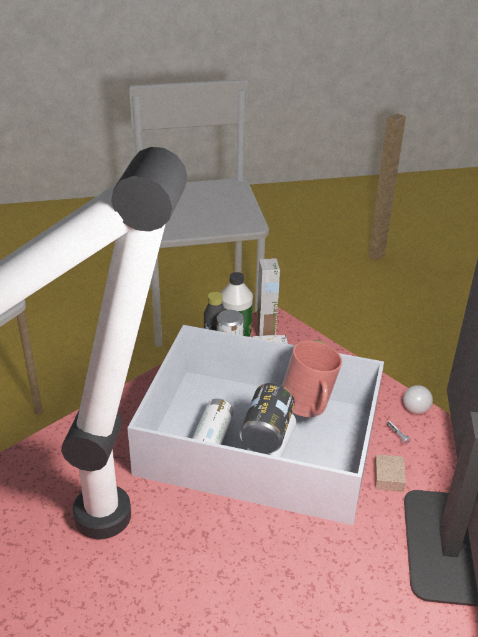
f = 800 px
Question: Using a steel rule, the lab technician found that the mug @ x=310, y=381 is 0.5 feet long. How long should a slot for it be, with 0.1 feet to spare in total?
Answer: 0.6 feet

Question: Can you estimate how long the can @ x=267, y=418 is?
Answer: 0.5 feet

